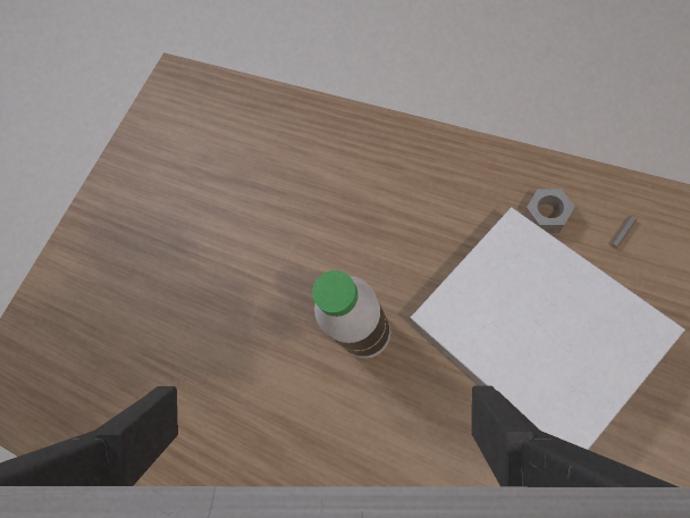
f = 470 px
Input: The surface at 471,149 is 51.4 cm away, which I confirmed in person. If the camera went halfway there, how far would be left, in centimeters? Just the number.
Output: 25.7
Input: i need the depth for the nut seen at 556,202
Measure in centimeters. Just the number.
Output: 46.6
